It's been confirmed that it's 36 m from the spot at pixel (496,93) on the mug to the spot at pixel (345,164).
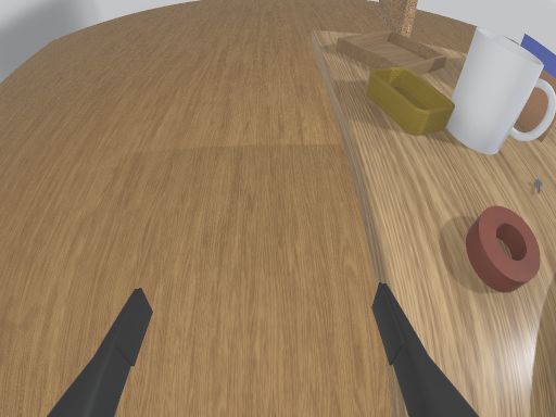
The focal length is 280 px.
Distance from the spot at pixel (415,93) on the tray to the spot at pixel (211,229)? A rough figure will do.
30 inches
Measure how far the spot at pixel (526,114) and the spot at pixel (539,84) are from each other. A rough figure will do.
5 inches
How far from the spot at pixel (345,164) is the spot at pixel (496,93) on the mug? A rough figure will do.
About 36 inches, going by the photo. Is 36 m a typo?
